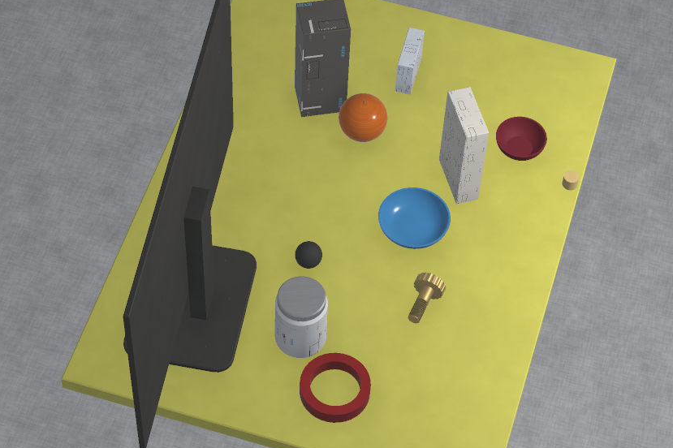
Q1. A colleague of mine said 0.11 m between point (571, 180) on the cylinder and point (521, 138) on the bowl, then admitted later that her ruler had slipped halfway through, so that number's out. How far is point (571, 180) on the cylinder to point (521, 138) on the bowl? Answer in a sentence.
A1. I'd say 0.12 m.

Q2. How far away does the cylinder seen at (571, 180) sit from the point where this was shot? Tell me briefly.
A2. Somewhere near 2.97 m.

